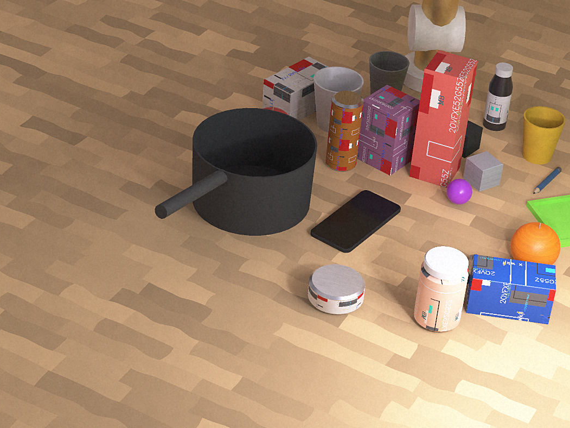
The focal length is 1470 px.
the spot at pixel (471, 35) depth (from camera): 10 ft
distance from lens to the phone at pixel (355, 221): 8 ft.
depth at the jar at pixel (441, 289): 7 ft
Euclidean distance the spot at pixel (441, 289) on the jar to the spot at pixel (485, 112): 2 ft
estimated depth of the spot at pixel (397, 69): 9 ft
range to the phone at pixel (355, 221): 8 ft
